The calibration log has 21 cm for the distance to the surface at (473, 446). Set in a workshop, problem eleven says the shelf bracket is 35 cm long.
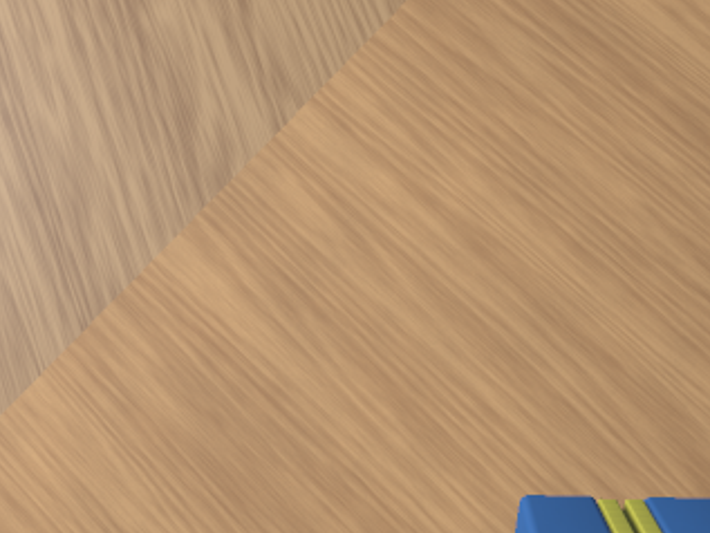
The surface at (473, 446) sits 21 cm from the camera.
